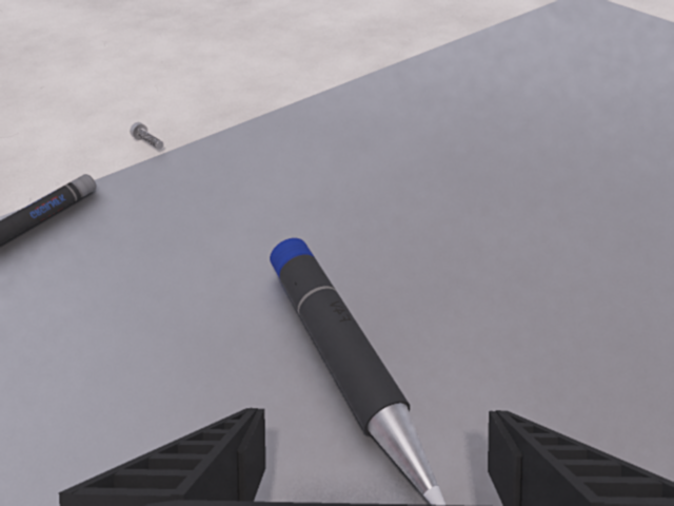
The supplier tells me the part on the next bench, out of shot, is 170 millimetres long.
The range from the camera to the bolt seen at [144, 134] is 315 millimetres.
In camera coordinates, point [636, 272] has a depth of 240 millimetres.
